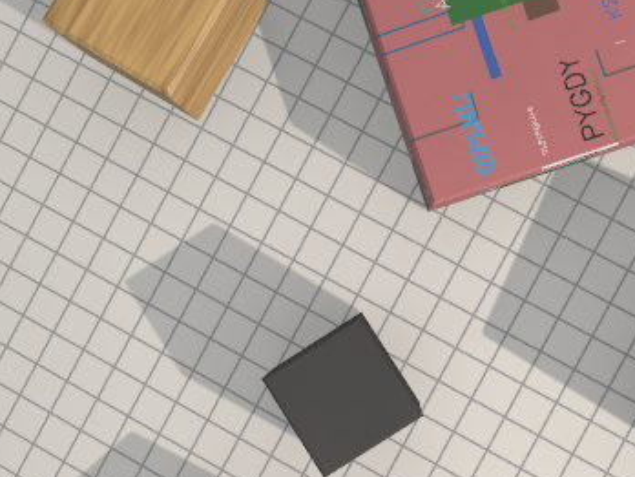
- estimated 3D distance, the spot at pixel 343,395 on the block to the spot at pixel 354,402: 3 mm
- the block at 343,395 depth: 218 mm
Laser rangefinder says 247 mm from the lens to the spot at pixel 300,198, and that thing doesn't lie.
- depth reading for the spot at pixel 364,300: 245 mm
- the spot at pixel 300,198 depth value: 247 mm
